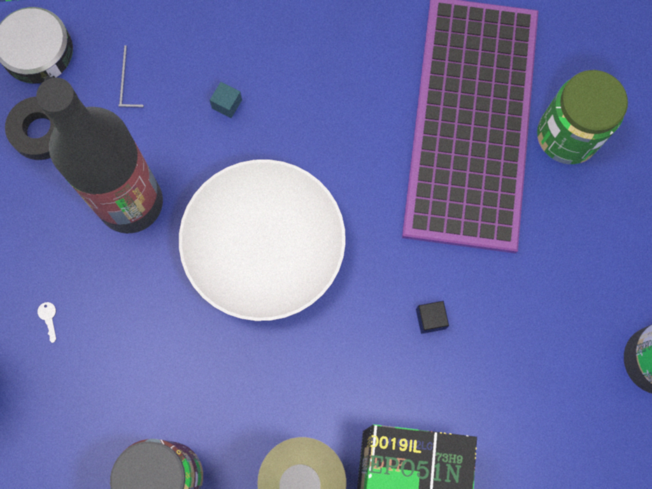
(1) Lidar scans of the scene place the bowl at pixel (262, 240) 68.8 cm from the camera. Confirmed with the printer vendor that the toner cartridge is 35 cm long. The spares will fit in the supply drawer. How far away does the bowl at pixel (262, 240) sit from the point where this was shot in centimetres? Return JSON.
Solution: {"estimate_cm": 68.8}
